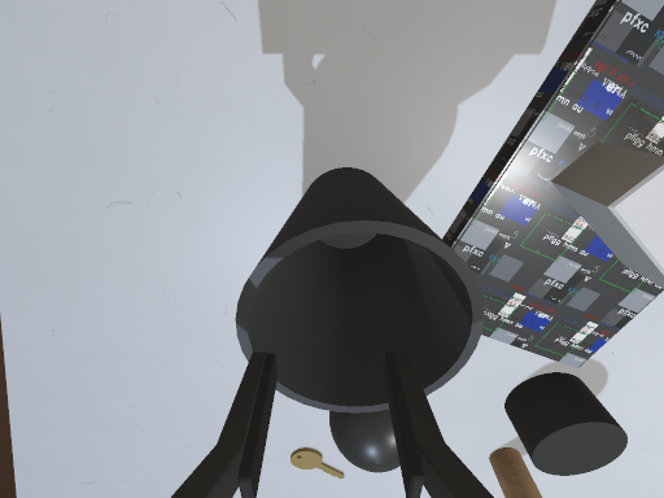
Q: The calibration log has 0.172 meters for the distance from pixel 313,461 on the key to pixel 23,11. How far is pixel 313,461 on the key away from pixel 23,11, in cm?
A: 17.2
